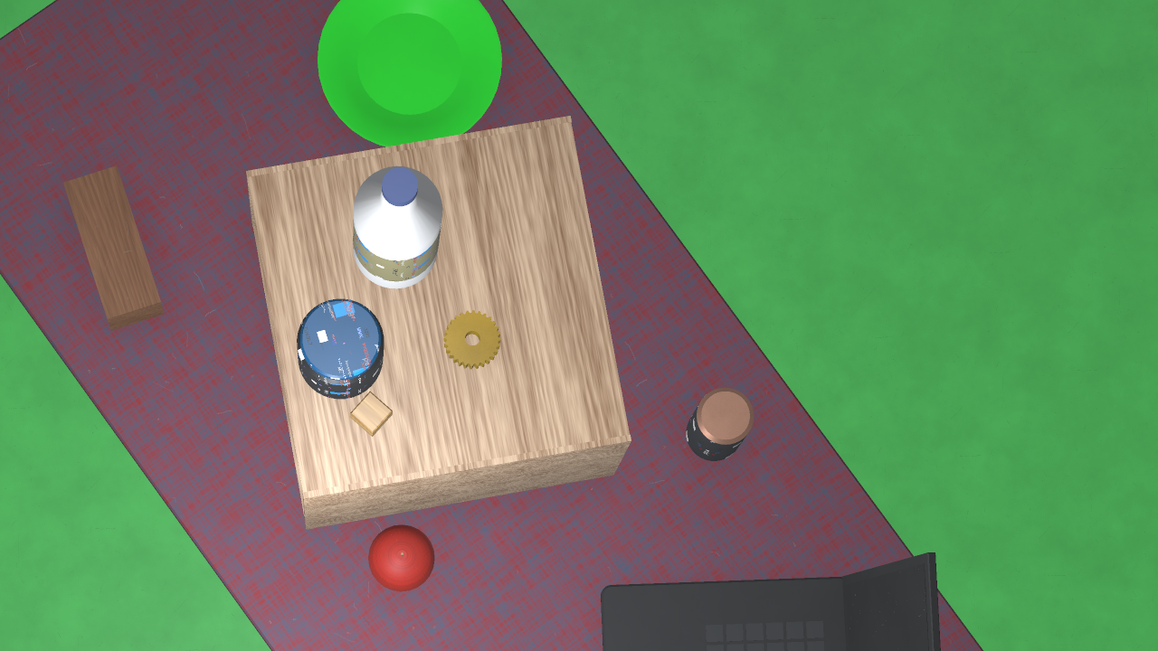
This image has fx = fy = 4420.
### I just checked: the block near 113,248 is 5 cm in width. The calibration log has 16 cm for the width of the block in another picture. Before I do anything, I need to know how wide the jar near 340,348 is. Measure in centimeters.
7 cm wide.

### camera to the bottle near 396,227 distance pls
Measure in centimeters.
The camera is 357 cm from the bottle near 396,227.

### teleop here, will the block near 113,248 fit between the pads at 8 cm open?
yep

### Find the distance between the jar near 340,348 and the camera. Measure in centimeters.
The depth is 366 cm.

